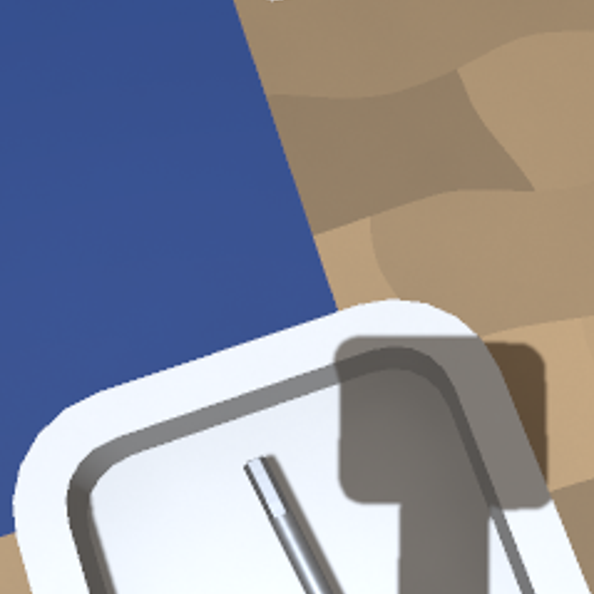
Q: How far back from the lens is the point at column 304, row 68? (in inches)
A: Roughly 8.5 in.
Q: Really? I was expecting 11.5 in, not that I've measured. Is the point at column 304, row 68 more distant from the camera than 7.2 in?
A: Yes
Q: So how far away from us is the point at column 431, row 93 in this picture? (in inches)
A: 8.4 in or so.
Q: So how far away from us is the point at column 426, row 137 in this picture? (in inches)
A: The depth is 8.3 in.
